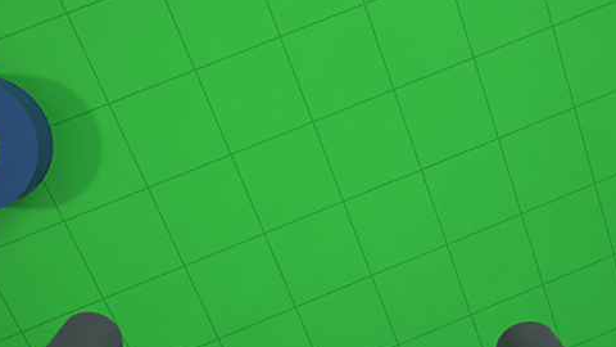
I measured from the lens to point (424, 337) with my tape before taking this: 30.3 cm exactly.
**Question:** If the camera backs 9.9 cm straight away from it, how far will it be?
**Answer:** 40.2 cm

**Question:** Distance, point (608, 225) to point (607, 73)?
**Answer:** 8.7 cm

